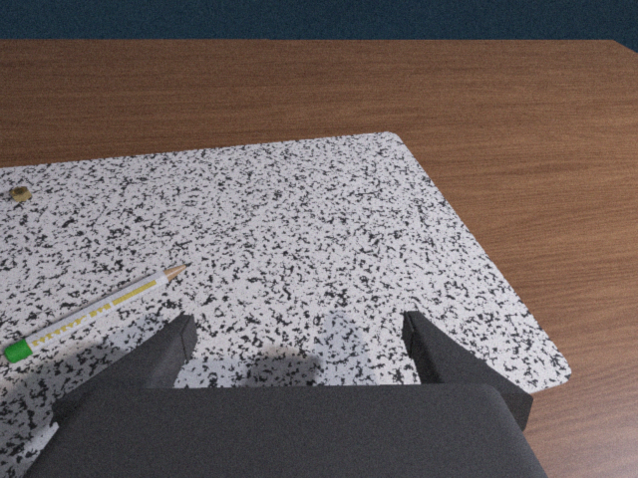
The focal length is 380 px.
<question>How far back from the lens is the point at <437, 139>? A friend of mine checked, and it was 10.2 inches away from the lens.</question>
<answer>10.2 inches</answer>
